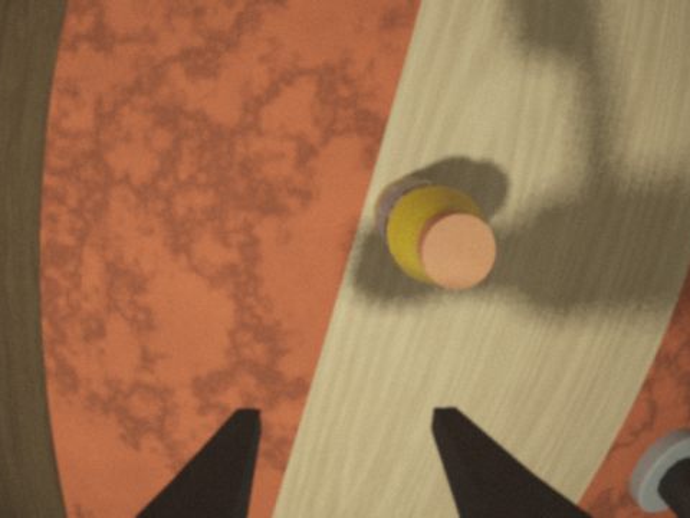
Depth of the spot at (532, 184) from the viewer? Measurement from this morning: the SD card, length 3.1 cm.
Around 29.2 cm.
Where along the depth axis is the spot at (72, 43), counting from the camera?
Estimated at 25.9 cm.
